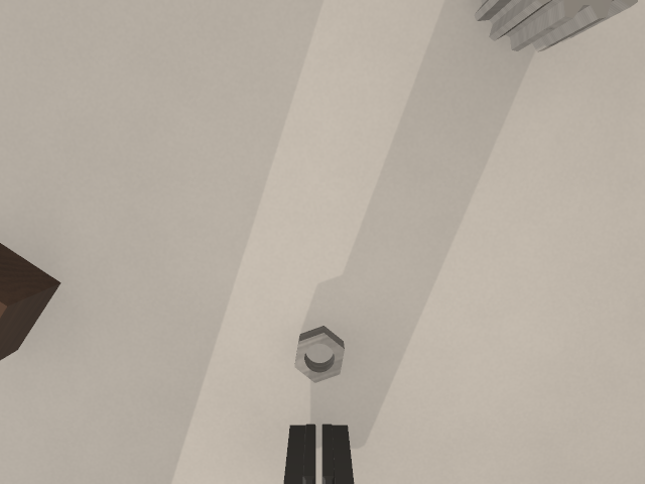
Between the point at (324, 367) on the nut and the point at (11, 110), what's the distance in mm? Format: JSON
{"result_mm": 83}
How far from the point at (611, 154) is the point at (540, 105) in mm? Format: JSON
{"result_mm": 18}
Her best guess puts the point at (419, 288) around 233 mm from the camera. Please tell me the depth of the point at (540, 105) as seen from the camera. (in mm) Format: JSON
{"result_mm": 101}
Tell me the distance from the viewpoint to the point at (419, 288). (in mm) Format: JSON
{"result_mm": 106}
